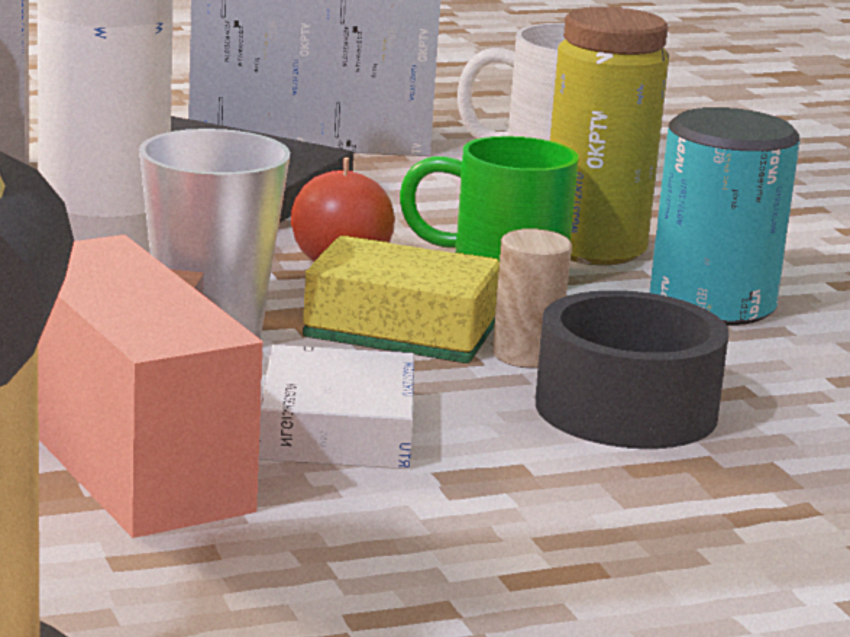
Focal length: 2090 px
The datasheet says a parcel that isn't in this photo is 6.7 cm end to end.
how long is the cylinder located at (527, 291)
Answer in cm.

7.3

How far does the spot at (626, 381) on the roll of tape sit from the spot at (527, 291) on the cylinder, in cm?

10.3

